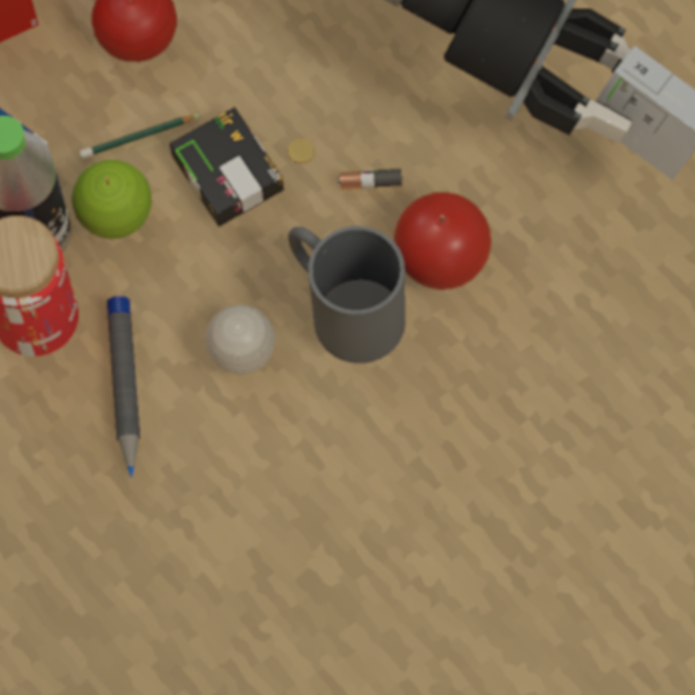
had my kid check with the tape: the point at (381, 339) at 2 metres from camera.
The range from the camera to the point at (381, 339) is 2 metres.
